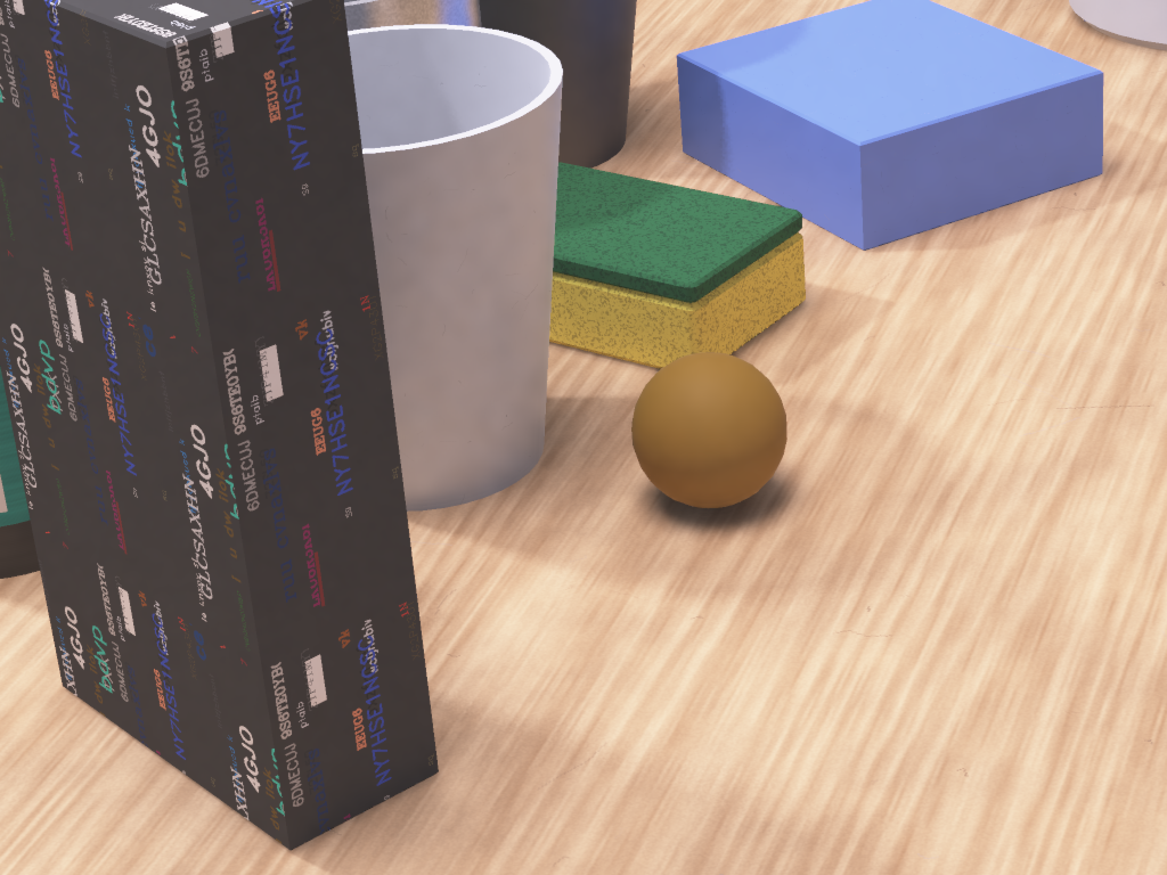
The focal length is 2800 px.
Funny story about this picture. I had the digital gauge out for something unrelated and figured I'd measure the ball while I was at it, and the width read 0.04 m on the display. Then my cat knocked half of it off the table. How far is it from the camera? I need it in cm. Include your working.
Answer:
Real size = 4.0 cm (given)
Edge pixels: (654, 484), (764, 375)
Apparent size = √((764 − 654)² + (484 − 375)²) = 155 px
Depth = focal length × real size ÷ apparent size = 2800 × 4.0 ÷ 155 = 72.3 cm
